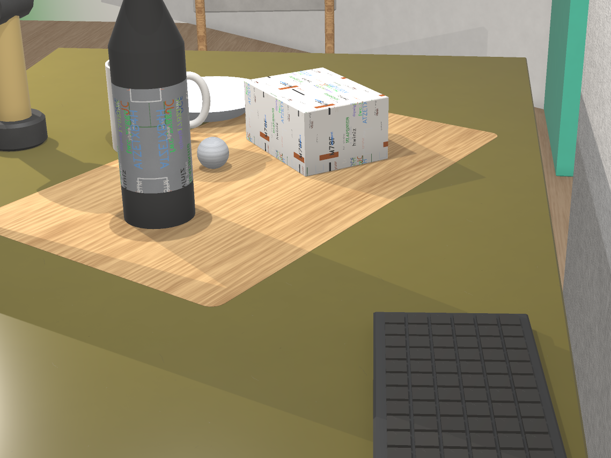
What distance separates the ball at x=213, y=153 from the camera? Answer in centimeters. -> 123.7 centimeters
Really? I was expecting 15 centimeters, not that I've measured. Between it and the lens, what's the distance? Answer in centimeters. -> 123.7 centimeters
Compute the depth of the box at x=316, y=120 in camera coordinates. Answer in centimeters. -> 121.1 centimeters
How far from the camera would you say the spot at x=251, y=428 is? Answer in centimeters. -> 77.1 centimeters
